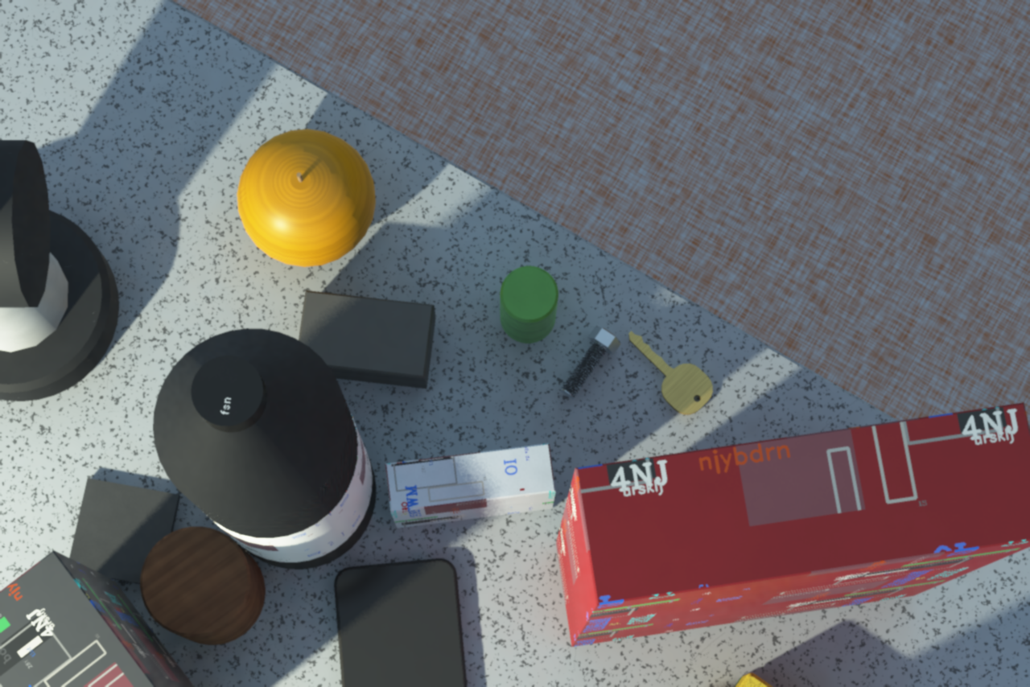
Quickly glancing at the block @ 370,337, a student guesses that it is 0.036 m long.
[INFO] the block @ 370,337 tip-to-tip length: 0.074 m
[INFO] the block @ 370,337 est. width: 0.047 m
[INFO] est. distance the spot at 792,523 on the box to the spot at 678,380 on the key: 0.309 m
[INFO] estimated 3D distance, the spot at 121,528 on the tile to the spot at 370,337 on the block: 0.177 m
